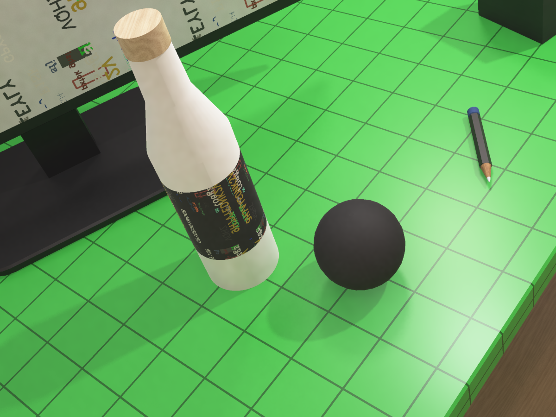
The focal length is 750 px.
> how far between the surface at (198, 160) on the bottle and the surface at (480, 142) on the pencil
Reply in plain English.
That's roughly 25.7cm.
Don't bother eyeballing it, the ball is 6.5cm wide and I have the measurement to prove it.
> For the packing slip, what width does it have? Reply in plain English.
I'll go with the given 6.5cm.
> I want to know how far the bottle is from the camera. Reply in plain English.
The camera is 49cm from the bottle.
